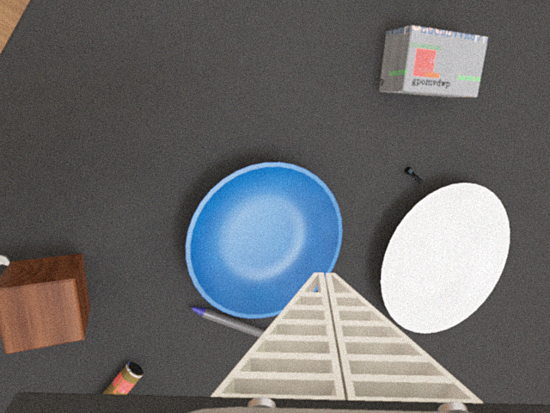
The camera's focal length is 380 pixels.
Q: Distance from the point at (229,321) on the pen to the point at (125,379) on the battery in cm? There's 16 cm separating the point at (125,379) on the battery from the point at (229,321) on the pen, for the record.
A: The stated value is 16 cm.
